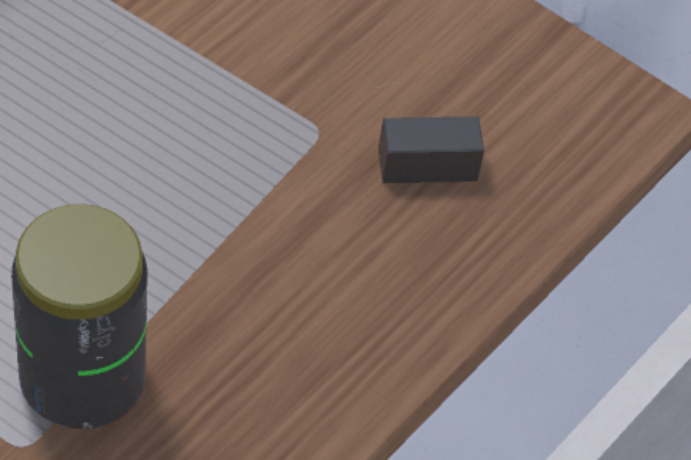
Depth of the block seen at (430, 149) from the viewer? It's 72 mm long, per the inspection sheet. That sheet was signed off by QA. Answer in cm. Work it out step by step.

Physical size = 7.2 cm, as given
Edge pixels: (378, 150), (483, 148)
Apparent size = √((483 − 378)² + (150 − 148)²) = 105 px
Focal length ≈ 2090 px
Depth = focal length × physical size / apparent size = 2090 × 7.2 / 105 = 143.3 cm
